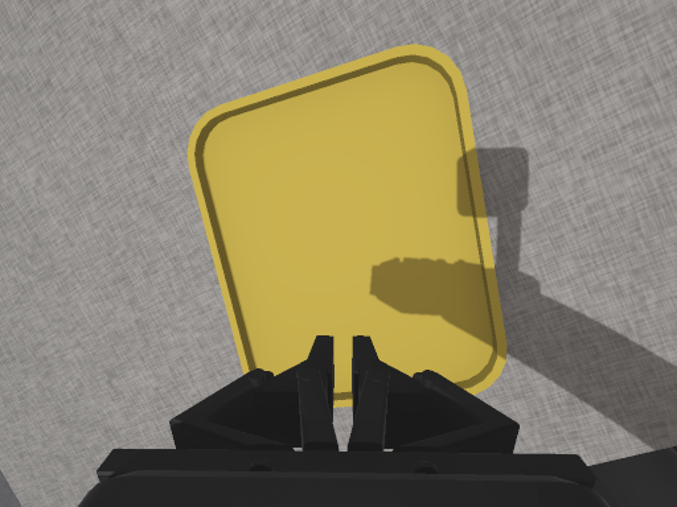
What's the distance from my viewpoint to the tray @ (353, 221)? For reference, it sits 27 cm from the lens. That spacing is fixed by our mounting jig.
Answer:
27 cm.
